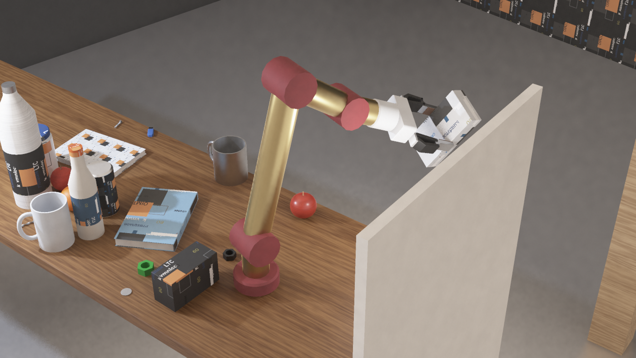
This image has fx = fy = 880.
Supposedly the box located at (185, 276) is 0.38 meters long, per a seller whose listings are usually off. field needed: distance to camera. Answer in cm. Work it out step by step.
True size ≈ 15.6 cm
Edges: (154, 298), (216, 252)
Apparent size = sqrt((216 - 154)^2 + (298 - 252)^2) = 77 px
Distance from the camera = focal length * true size / apparent size = 880 * 15.6 / 77 = 178.3 cm
